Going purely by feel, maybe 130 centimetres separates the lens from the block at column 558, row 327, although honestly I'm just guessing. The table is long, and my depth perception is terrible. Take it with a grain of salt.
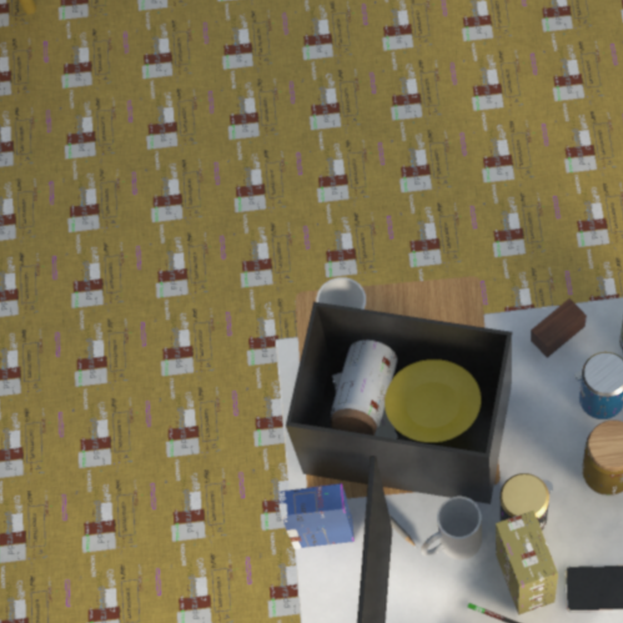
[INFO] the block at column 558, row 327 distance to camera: 258 centimetres
